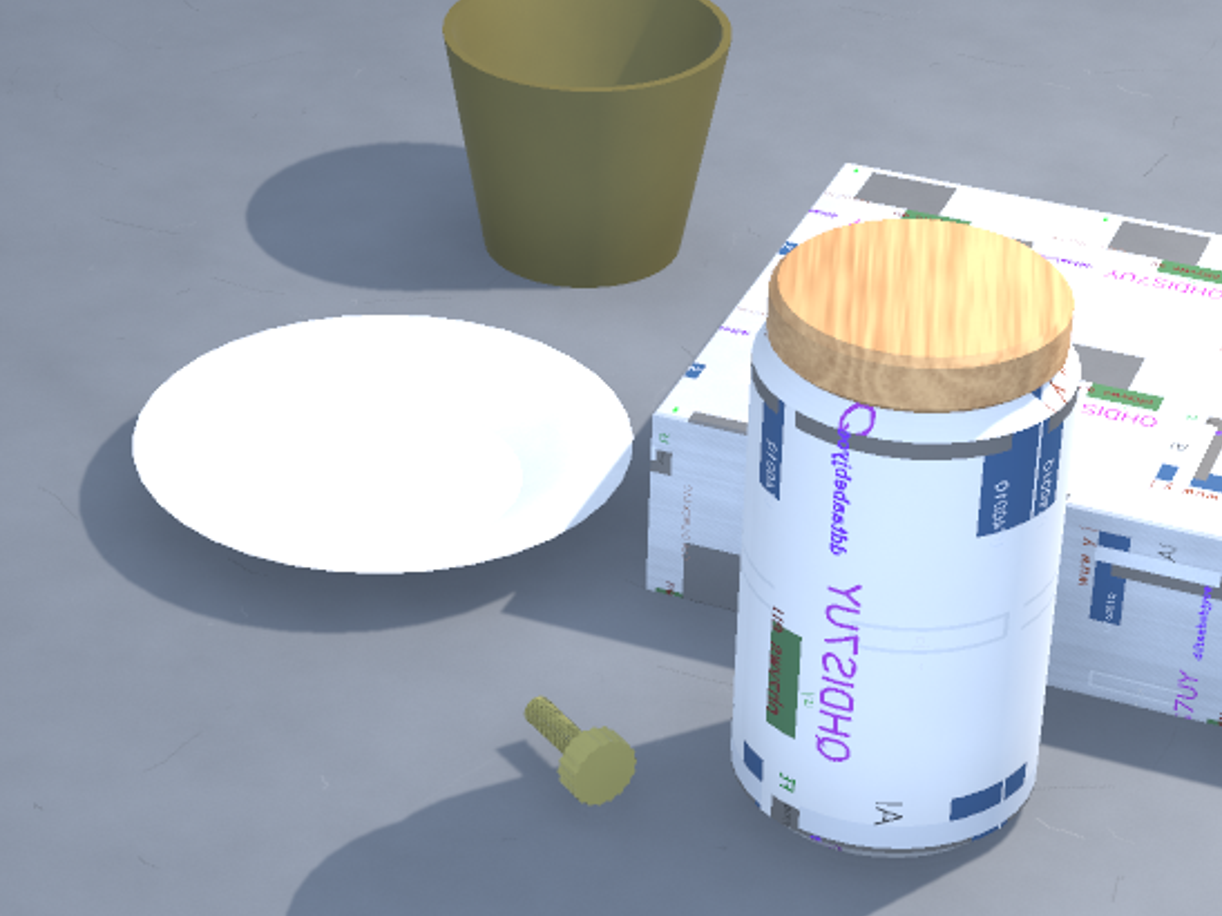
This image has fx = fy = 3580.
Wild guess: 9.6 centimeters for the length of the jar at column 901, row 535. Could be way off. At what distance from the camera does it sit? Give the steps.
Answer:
Actual size: about 15.8 cm
Opposite edges: (861, 855), (932, 220)
Size in the image = sqrt((932 - 861)^2 + (855 - 220)^2) = 639 px
Depth = focal length * actual size / size in the image = 3580 * 15.8 / 639 = 88.5 cm
